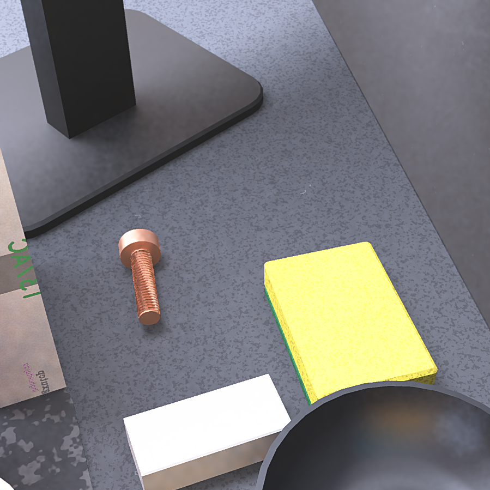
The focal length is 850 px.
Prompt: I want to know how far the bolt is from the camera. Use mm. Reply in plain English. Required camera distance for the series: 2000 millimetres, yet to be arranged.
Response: Roughly 467 millimetres from the viewpoint.

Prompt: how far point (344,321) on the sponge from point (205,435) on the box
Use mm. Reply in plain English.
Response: approx 94 millimetres

